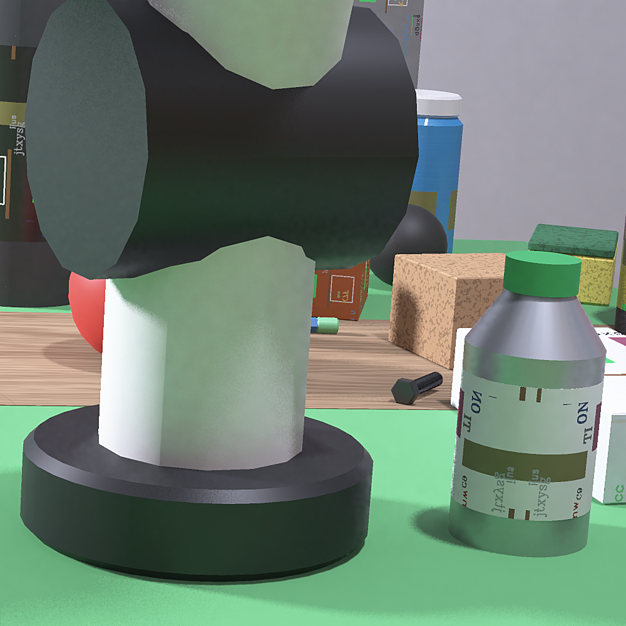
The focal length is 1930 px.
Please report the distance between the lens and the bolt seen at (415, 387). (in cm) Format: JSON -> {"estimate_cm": 98.2}
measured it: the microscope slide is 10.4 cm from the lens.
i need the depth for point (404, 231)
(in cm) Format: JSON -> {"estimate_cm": 127.4}
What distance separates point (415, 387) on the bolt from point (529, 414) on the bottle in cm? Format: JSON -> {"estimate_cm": 23.8}
